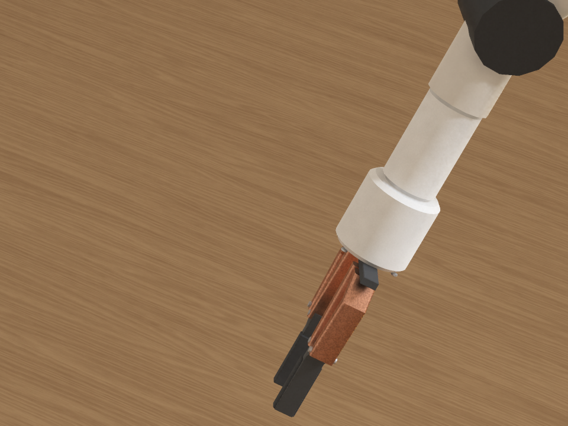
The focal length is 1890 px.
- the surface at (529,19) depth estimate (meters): 1.24
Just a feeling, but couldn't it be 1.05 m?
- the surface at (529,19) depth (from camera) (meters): 1.24
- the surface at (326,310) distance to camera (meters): 1.33
